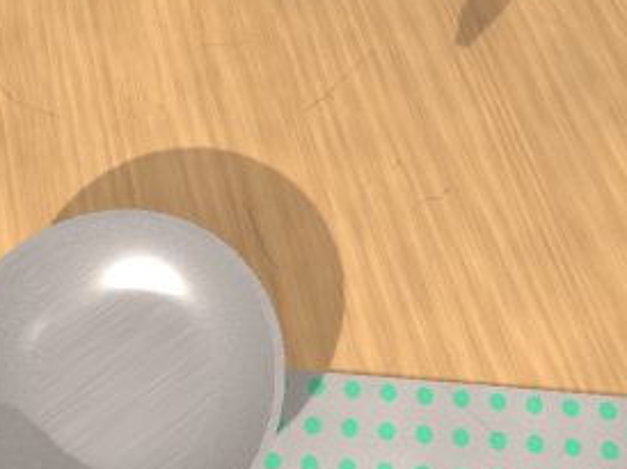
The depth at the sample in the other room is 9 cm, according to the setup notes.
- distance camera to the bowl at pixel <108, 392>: 24.7 cm.
